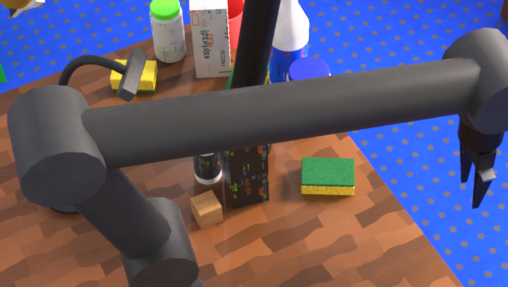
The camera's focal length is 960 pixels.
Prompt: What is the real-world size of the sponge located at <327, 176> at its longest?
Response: I'd put the sponge located at <327, 176> at 0.3ft.

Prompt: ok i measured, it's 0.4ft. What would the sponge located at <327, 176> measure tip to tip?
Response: You said it's 0.4ft.

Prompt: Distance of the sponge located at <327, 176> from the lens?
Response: The camera is 7.3ft from the sponge located at <327, 176>.

